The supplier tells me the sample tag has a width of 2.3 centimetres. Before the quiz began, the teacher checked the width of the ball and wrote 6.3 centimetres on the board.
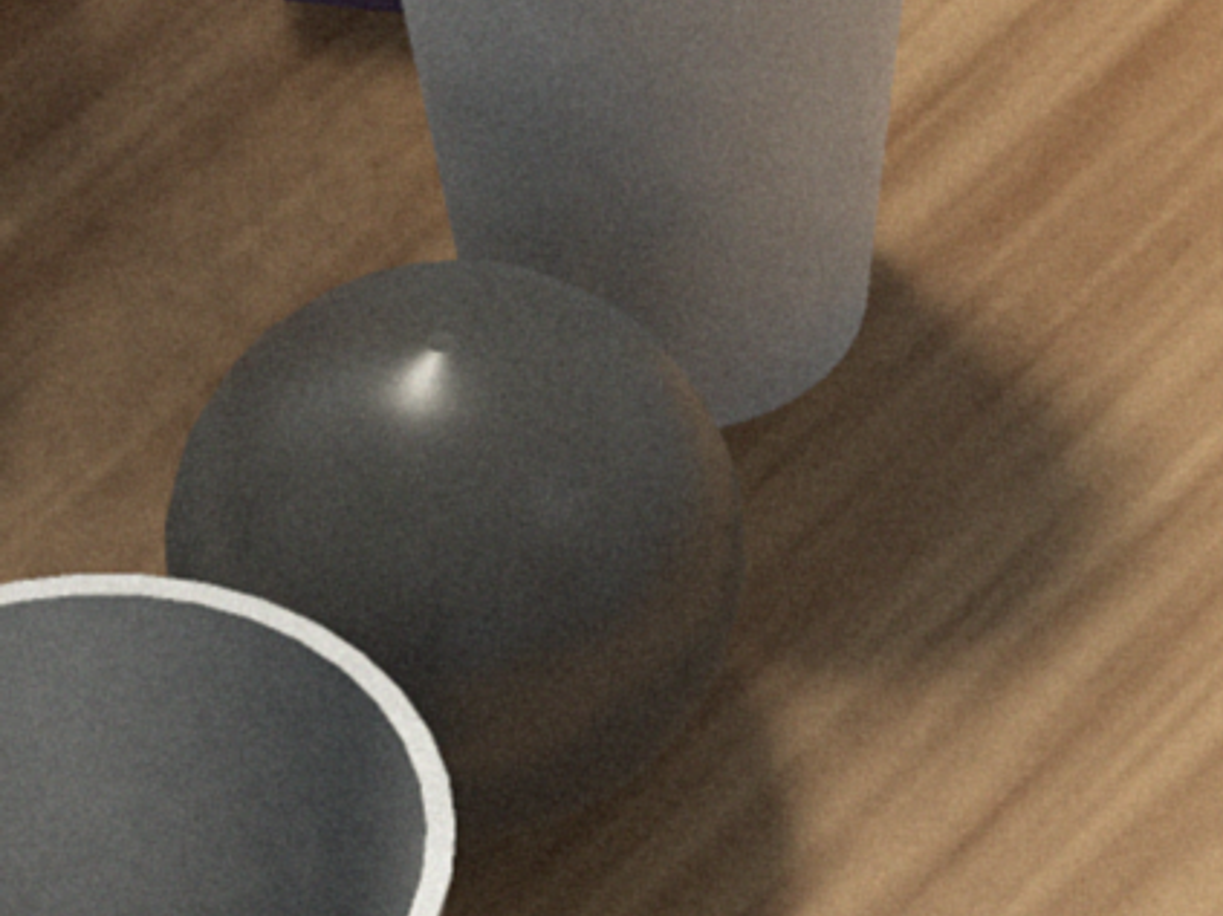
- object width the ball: 6.3 centimetres
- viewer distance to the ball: 86.2 centimetres
